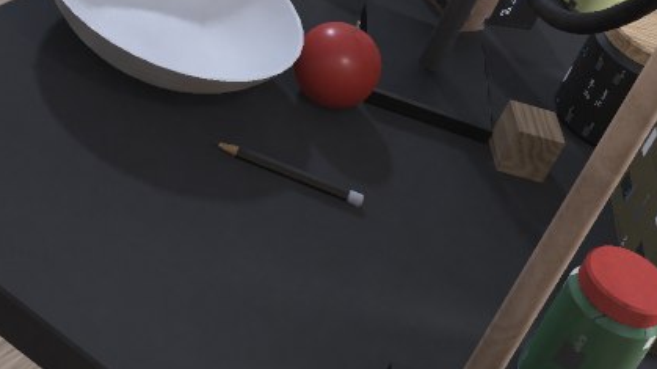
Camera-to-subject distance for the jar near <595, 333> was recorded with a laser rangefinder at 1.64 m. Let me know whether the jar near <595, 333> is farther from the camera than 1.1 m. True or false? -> True
